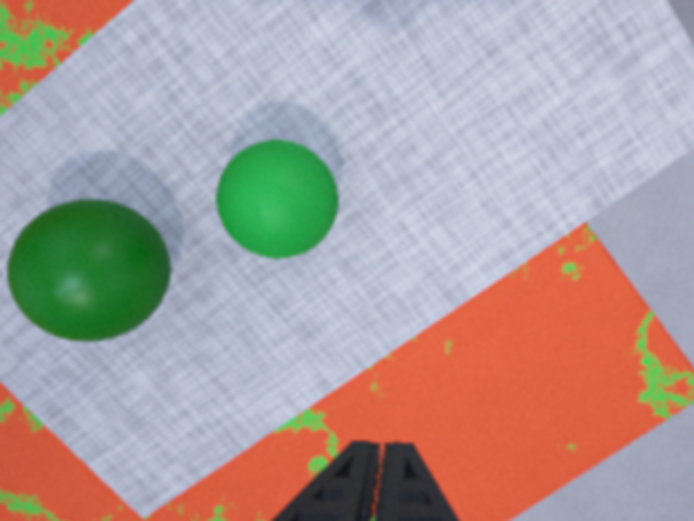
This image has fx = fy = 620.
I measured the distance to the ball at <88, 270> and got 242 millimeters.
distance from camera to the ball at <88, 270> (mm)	242
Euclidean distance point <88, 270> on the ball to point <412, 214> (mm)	129
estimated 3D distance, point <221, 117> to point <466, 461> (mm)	202
